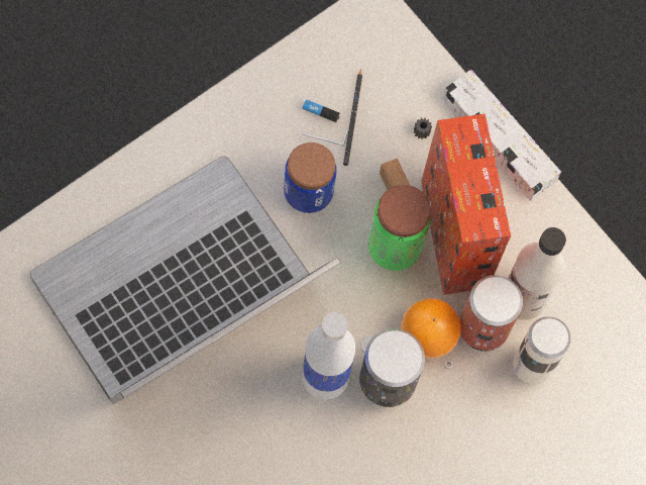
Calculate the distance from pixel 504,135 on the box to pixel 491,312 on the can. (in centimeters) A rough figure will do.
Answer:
Roughly 29 cm
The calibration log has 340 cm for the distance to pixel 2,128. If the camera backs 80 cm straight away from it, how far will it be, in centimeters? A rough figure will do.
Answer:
420 cm
